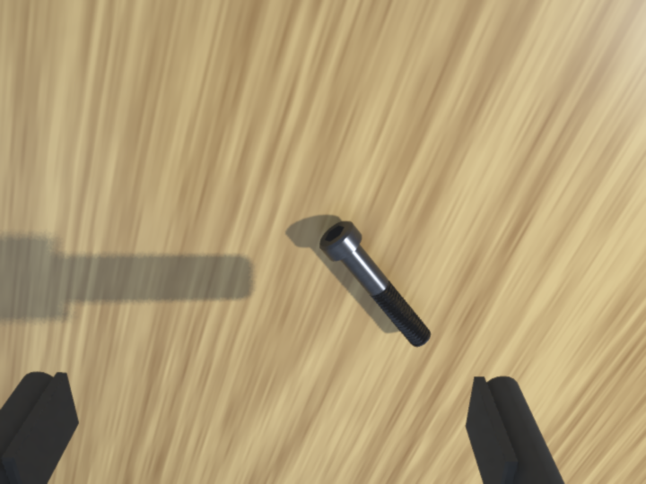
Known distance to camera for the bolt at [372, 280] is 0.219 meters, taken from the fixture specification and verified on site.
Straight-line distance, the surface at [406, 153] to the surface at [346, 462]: 0.169 meters.
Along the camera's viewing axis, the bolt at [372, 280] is 0.219 meters out.
